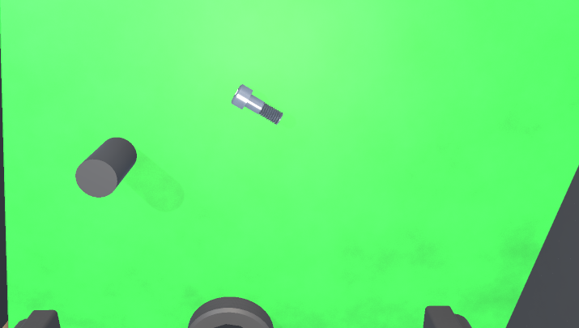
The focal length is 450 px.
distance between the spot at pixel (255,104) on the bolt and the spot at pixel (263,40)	5 centimeters
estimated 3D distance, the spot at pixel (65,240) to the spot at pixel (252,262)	18 centimeters
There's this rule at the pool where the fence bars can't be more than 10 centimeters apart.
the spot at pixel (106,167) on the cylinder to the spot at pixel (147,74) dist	9 centimeters
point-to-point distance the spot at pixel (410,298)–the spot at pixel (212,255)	20 centimeters
